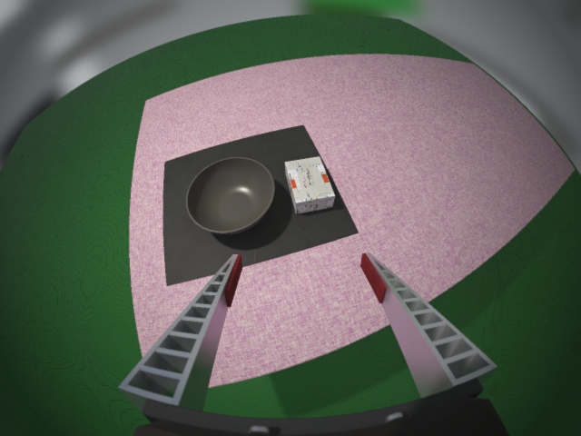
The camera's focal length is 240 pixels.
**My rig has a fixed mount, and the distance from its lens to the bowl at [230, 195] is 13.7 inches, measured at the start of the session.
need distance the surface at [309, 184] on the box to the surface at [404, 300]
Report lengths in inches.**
10.3 inches

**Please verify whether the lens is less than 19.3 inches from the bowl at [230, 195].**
yes

